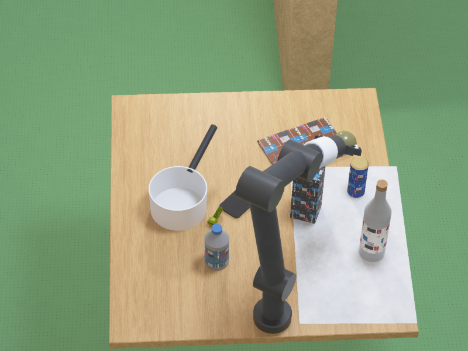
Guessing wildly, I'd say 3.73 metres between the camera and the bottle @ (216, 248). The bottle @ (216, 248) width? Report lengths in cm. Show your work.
Depth ≈ 367.7 cm
Opposite edges: (205, 247), (229, 247)
Apparent size = 229 − 205 = 24 px
Focal length ≈ 1310 px
Actual size = depth × apparent size ÷ focal length = 367.7 × 24 ÷ 1310 = 6.7 cm
